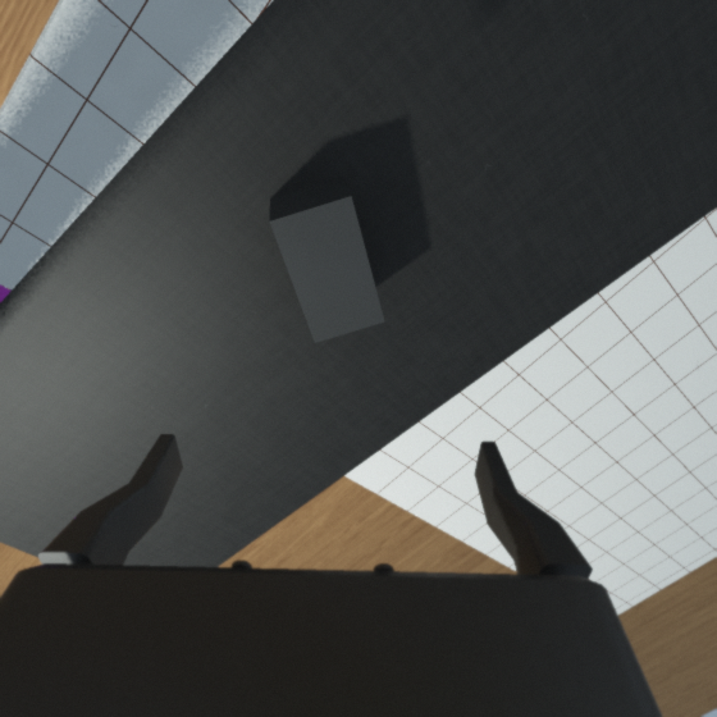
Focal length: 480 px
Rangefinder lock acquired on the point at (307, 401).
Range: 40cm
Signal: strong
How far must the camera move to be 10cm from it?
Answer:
30cm
